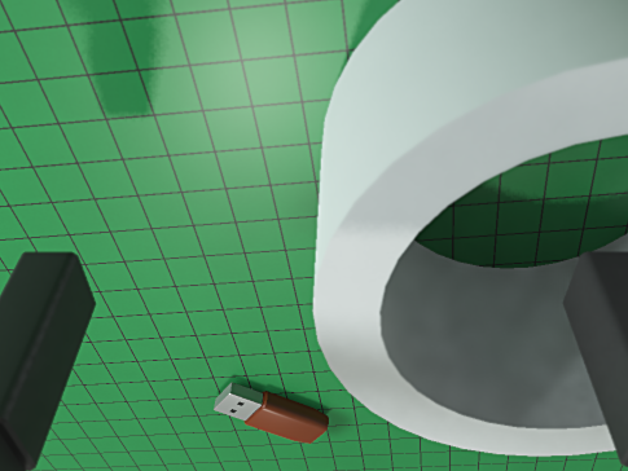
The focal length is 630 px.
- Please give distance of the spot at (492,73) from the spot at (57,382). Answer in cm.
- 8.6 centimetres
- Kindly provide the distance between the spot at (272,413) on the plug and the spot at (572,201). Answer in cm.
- 11.7 centimetres
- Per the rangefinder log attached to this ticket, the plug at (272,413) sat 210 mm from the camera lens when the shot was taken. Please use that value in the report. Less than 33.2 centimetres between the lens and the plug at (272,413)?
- yes
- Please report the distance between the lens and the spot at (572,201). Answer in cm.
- 15.3 centimetres
